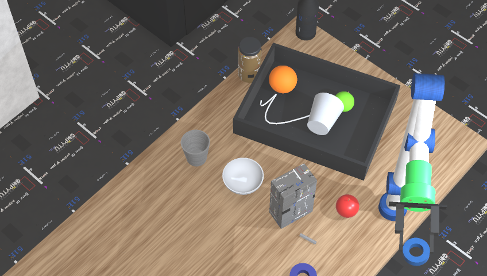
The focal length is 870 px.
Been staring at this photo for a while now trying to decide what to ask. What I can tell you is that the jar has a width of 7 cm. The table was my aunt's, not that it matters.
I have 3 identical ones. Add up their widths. It works out to 21 cm.
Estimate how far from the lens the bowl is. Depth: 261 cm.
